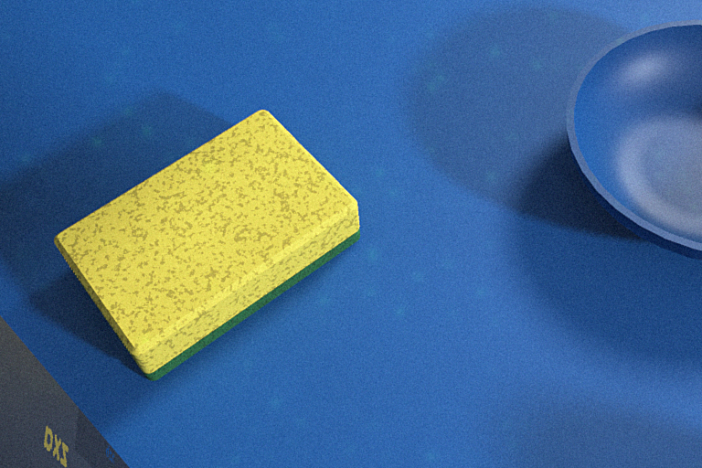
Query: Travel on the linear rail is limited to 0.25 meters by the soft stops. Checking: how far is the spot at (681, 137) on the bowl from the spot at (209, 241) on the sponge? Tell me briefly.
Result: 0.203 meters or so.
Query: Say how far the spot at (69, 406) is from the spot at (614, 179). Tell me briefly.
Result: 0.232 meters
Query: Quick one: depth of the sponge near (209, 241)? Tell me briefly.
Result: Close to 0.331 meters.
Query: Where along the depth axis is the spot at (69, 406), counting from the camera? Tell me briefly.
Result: About 0.239 meters.
